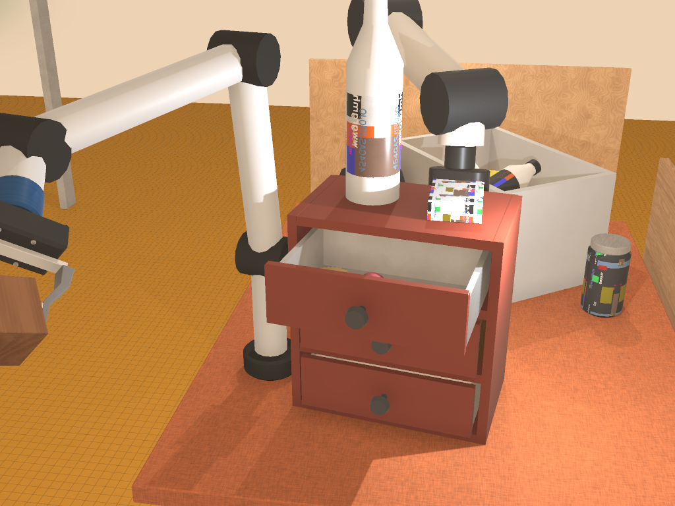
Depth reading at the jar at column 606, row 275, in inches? 55.1 inches
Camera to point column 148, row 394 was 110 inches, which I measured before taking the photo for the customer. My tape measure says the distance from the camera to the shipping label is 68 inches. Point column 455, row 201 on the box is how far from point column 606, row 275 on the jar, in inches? 20.3 inches
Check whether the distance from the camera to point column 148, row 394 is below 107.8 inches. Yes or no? no
